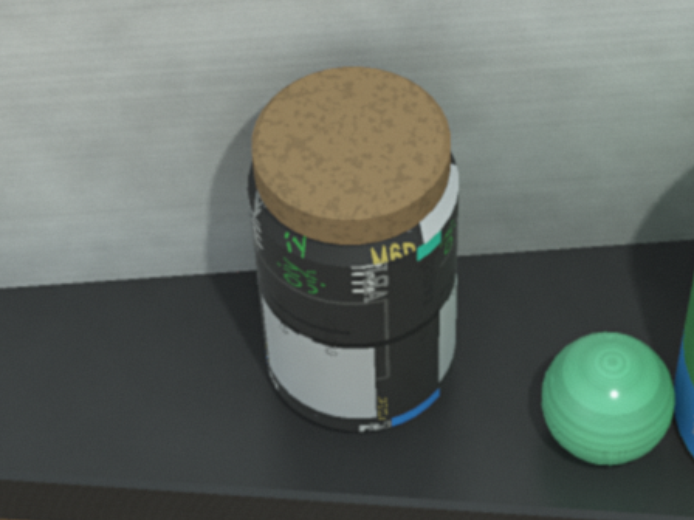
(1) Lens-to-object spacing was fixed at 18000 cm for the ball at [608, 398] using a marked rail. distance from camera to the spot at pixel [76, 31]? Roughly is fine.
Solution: 55 cm.
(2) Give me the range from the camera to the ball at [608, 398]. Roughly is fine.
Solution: Roughly 57 cm. The 18000 cm figure must have the wrong number or unit.
